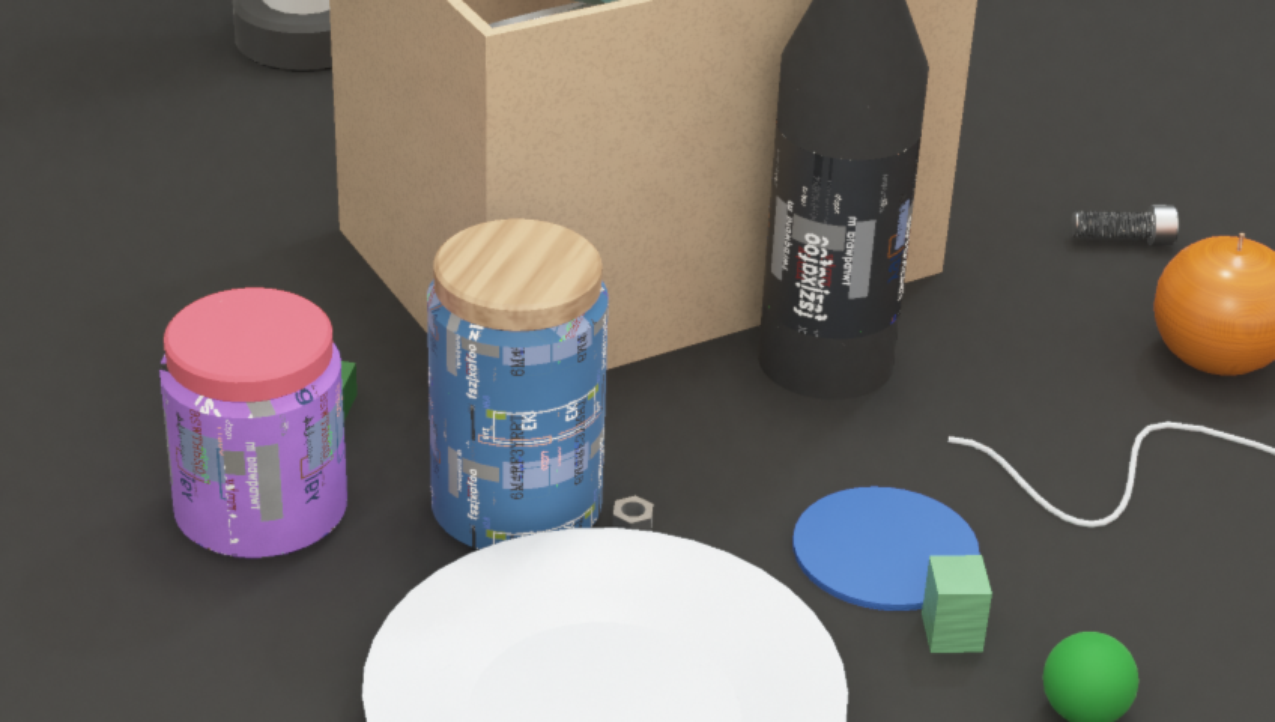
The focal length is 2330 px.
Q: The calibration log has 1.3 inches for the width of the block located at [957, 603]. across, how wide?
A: 1.3 inches.
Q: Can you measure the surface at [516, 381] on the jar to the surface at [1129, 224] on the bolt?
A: 19.6 inches.
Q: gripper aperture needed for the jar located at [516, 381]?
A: 3.4 inches.
